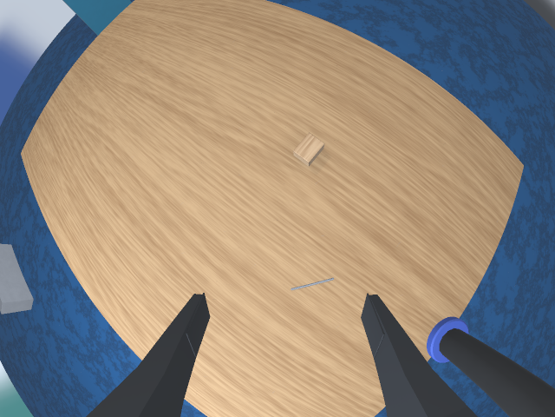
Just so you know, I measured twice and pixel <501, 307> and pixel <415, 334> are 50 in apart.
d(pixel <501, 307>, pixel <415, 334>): 50 in
